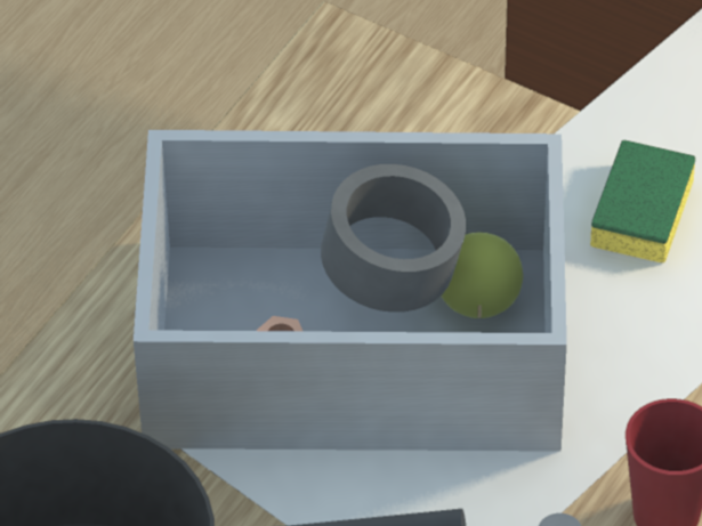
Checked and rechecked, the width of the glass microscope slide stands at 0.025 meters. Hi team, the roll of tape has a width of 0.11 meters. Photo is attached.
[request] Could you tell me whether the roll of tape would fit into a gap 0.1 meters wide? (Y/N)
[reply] N
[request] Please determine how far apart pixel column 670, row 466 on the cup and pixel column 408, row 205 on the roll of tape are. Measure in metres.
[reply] Straight line: 0.32 meters.
